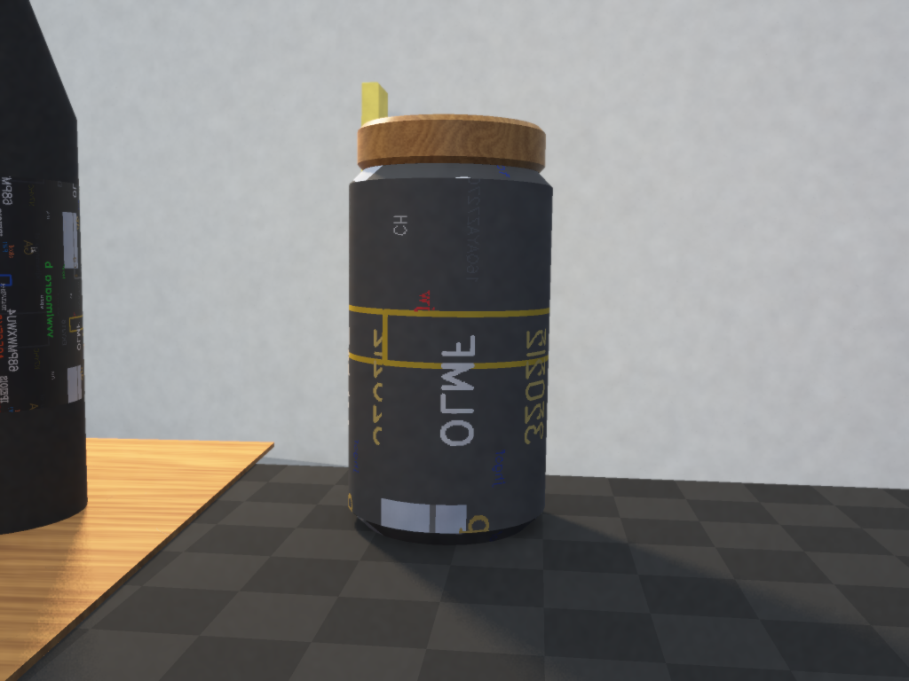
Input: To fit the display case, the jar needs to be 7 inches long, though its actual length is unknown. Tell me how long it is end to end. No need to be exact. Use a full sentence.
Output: The true length of the jar, not its pixel size, is 5 inches.
